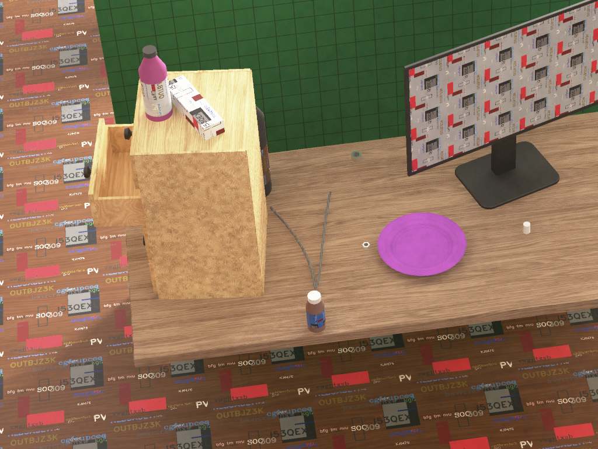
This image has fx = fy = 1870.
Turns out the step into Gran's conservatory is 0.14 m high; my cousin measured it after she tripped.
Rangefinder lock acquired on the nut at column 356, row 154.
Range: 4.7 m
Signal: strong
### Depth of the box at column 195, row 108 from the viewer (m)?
4.1

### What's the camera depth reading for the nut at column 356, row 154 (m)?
4.7

